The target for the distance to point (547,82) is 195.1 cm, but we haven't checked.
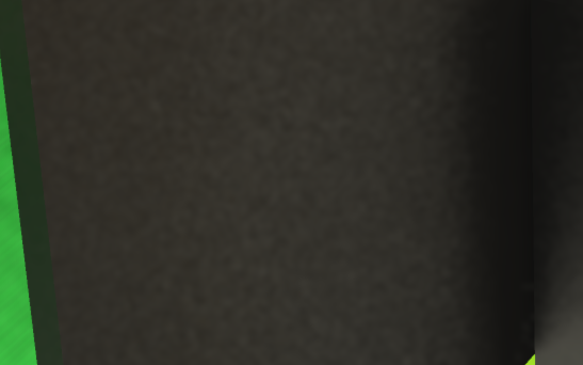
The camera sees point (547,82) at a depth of 89.3 cm.
